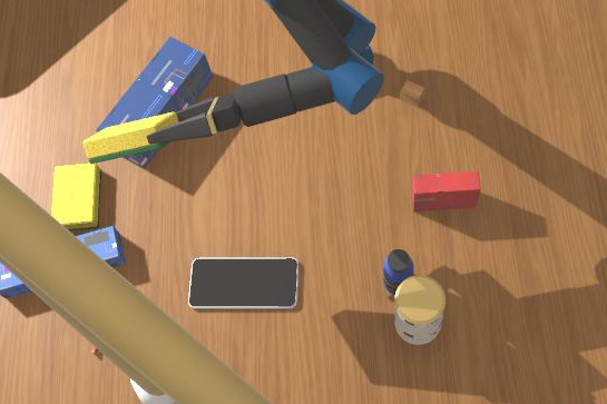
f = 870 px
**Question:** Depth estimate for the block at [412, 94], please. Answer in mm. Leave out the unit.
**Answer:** 1367

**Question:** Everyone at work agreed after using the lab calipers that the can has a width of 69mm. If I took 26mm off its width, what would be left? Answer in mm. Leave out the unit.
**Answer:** 43

